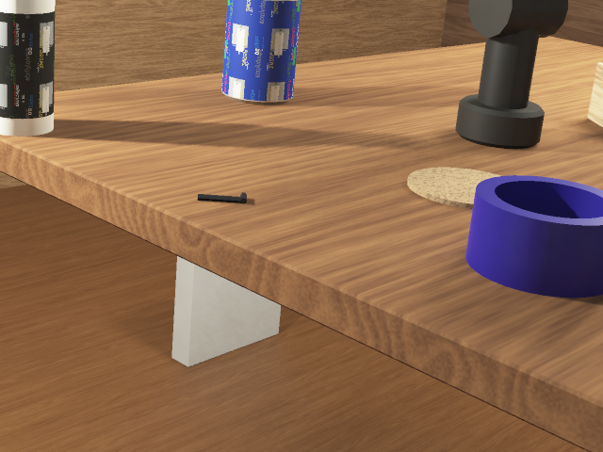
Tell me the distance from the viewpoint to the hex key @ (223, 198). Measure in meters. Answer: 0.77 metres
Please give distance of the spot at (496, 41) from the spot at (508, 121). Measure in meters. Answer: 0.075 metres
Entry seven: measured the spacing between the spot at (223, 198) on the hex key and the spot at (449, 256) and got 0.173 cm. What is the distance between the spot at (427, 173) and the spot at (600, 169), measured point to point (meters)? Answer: 0.183 metres
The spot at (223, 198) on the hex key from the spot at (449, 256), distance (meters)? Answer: It looks closer to 0.173 metres, so I'd double-check that 0.173 cm.
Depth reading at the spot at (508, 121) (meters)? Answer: 0.978 metres
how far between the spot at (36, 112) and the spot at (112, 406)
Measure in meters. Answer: 1.346 metres
